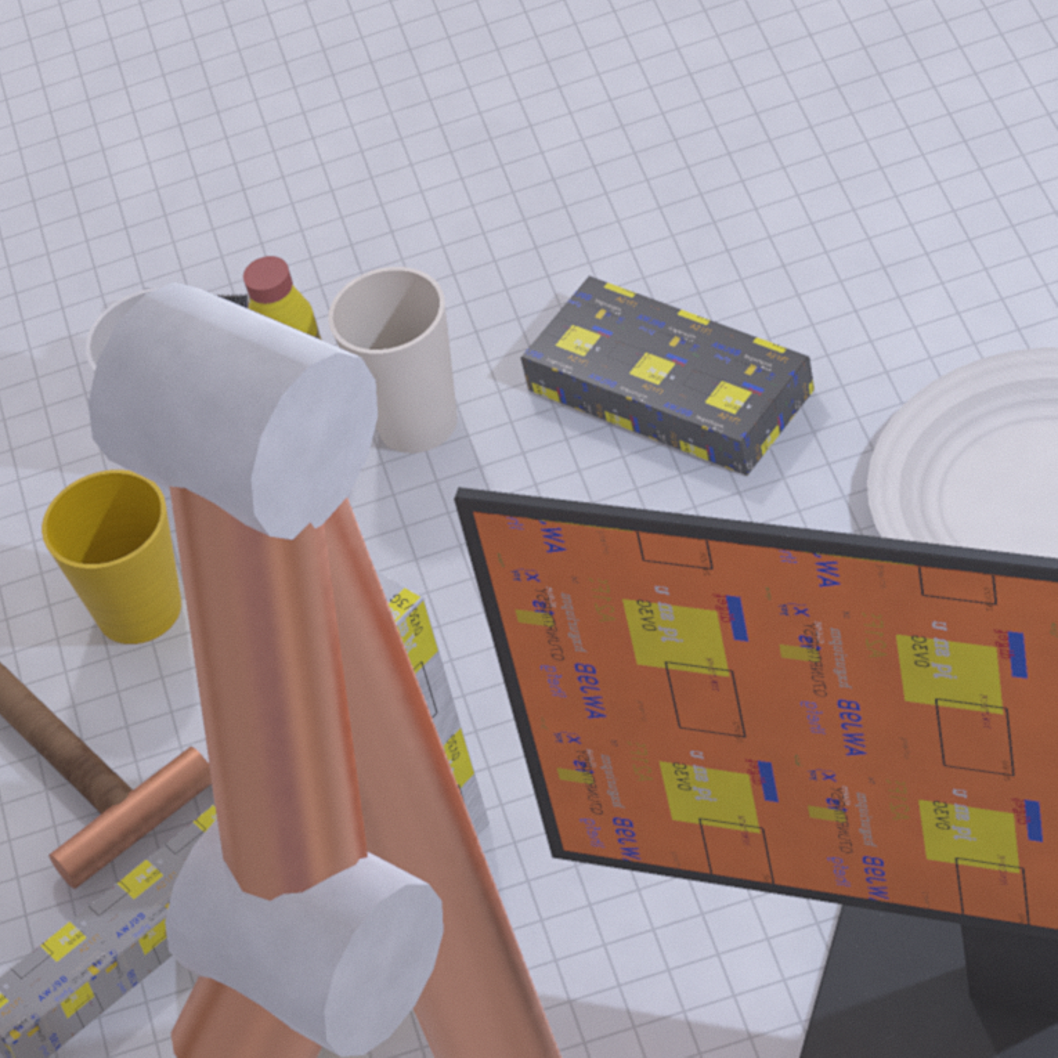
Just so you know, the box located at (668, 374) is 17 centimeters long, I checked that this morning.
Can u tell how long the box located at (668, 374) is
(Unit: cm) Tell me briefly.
17 centimeters, as you mentioned.
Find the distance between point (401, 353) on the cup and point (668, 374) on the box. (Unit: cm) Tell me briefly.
17 centimeters
